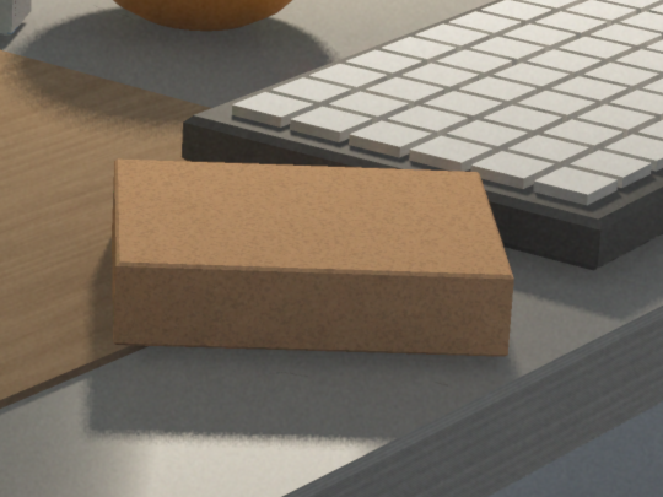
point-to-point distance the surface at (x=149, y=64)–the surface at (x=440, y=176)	0.18 m
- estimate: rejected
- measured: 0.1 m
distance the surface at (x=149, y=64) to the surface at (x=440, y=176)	0.1 m
